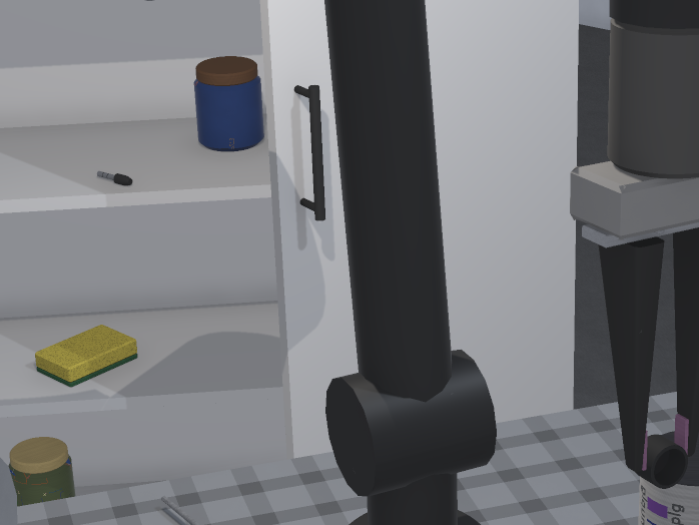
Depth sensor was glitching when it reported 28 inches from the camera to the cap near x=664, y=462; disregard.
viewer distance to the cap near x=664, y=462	36.2 inches
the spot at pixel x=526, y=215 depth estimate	83.7 inches
